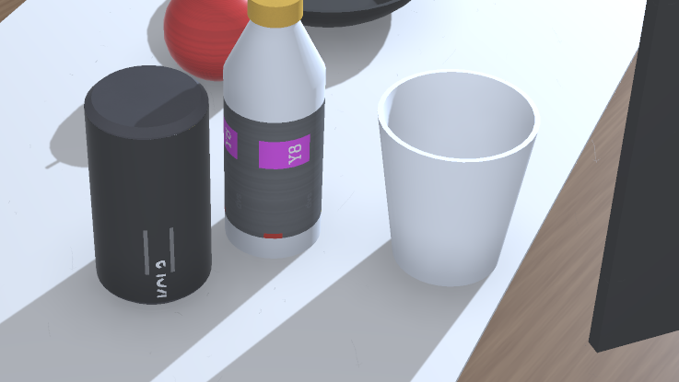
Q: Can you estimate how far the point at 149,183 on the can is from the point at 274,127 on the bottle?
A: 79 mm
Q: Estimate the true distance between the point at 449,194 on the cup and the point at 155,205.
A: 157 mm
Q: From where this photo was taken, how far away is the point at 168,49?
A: 1057 mm
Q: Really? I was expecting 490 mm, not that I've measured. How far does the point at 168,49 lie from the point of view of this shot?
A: 1057 mm
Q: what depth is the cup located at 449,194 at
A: 861 mm
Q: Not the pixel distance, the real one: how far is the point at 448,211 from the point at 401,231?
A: 42 mm
